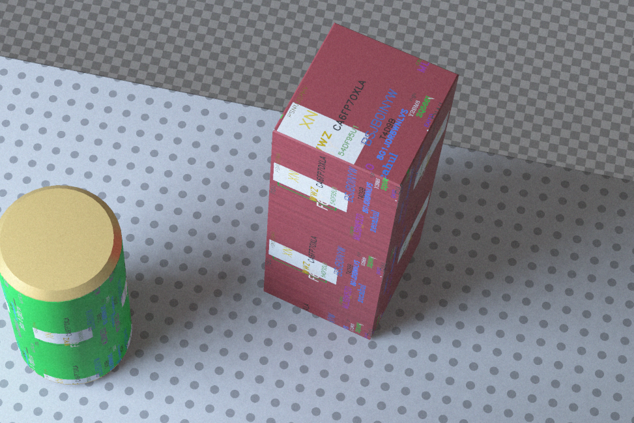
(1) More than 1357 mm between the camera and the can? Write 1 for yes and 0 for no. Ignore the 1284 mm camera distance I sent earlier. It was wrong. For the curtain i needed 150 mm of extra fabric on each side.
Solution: 0
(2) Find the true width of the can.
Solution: 64 mm
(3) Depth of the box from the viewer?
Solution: 825 mm
